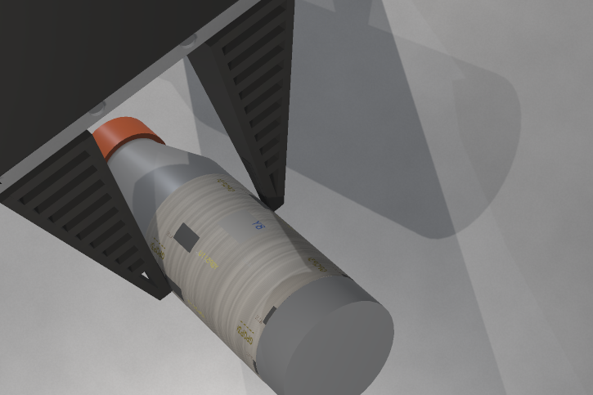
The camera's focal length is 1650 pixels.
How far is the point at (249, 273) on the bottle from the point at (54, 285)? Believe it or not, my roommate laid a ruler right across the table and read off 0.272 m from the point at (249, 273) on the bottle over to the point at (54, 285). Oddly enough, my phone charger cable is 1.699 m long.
Straight line: 0.272 m.
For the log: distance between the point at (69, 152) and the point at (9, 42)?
It comes to 0.047 m.
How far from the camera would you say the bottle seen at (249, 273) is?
The camera is 0.52 m from the bottle seen at (249, 273).
